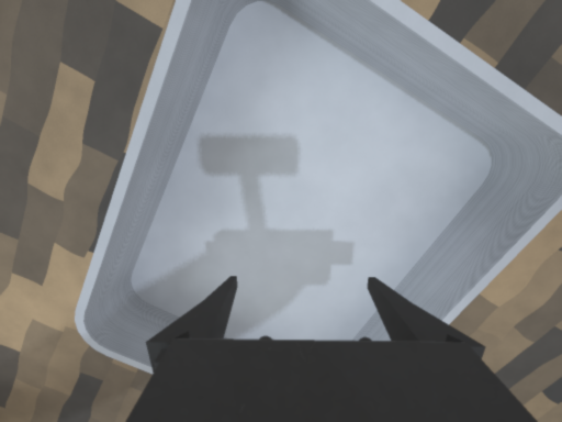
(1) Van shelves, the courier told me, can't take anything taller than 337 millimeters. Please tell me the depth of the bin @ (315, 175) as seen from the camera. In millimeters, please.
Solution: 190
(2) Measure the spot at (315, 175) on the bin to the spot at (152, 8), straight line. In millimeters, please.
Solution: 173
